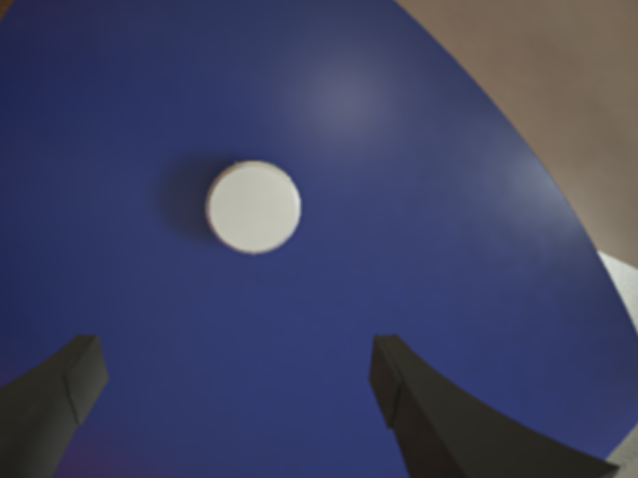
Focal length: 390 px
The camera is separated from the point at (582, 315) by 49.9 cm.
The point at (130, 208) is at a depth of 35.4 cm.
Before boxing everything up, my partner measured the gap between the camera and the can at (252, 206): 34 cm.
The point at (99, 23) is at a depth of 29.5 cm.
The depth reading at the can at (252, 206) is 34 cm.
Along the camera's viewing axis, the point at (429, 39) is 35.3 cm out.
